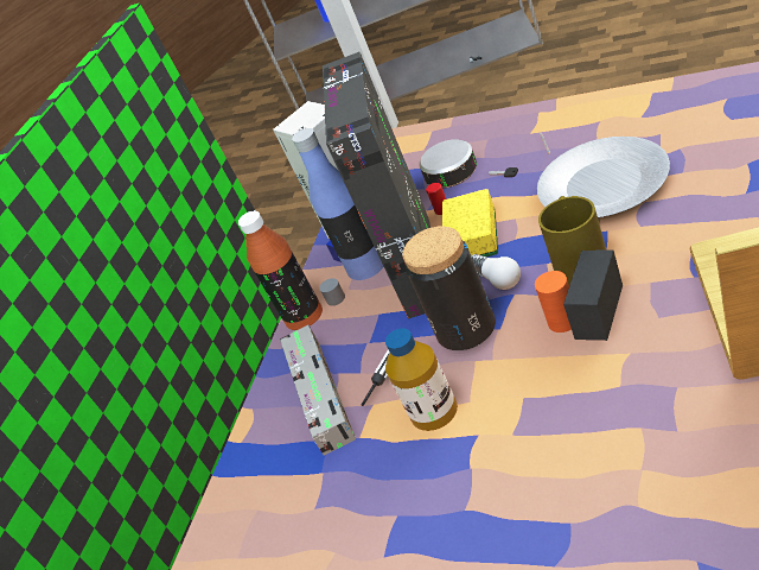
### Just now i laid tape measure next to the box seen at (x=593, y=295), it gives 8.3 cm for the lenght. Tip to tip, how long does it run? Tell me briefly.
8.3 cm end to end.

